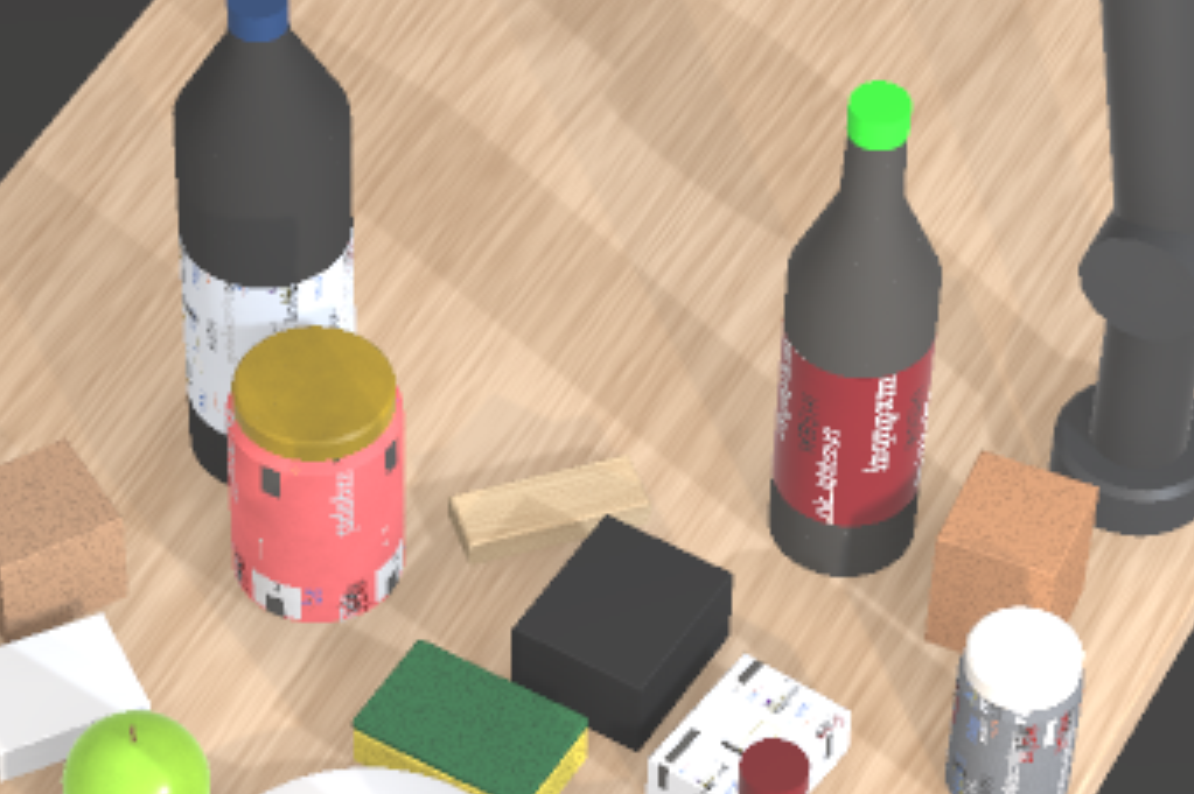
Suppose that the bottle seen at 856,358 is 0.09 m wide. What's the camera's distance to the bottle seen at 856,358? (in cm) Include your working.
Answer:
True span ≈ 9.0 cm (from the question)
Endpoints: (786, 322), (932, 335)
Apparent span = √((932 - 786)² + (335 - 322)²) = 147 px
Focal length ≈ 5140 px
Depth = focal length × true span / apparent span = 5140 × 9.0 / 147 = 314.7 cm
